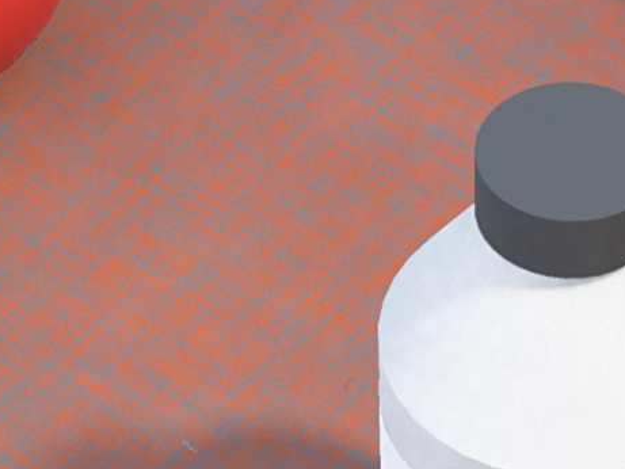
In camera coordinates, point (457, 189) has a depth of 79.8 cm.
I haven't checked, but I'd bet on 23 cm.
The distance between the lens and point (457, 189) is 79.8 cm.
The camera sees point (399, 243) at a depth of 78.9 cm.
